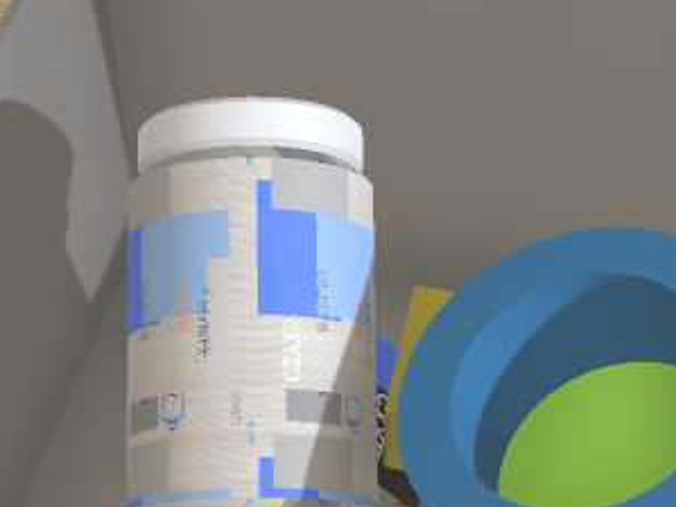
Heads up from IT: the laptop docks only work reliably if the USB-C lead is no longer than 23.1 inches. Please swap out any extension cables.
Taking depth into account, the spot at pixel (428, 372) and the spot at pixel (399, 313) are 9.1 inches apart.
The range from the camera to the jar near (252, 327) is 25.9 inches.
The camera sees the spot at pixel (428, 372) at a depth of 25.4 inches.
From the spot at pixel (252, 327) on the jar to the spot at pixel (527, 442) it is 4.7 inches.
